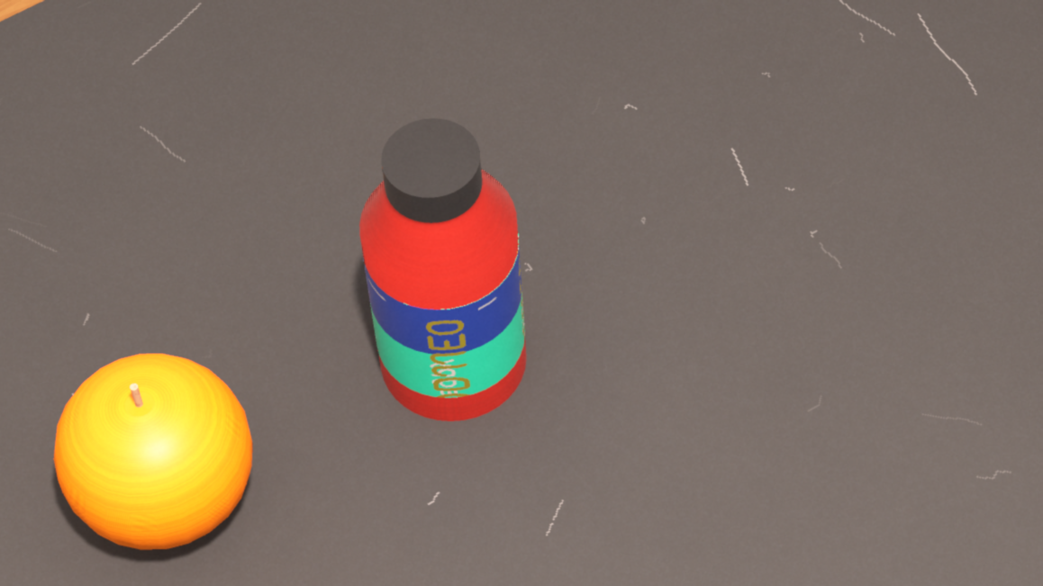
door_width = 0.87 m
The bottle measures 0.048 m across.
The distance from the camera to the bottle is 0.811 m.
